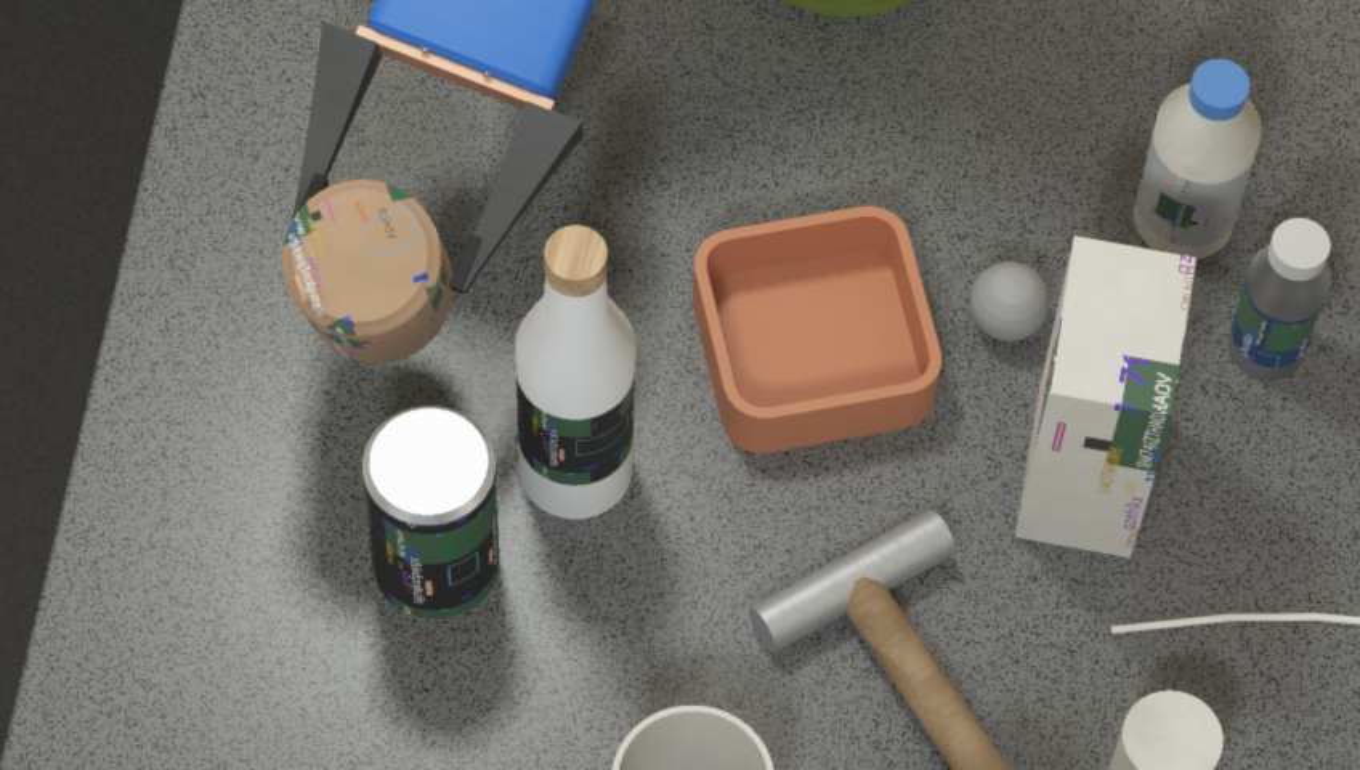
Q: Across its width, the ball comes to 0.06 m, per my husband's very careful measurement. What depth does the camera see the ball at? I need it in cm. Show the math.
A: Real size = 6.0 cm (your figure)
Opposite edges: (981, 329), (1037, 273)
Apparent size = √((1037 - 981)² + (329 - 273)²) = 79 px
Focal length ≈ 3890 px
Depth = focal length × real size / apparent size = 3890 × 6.0 / 79 = 295.4 cm
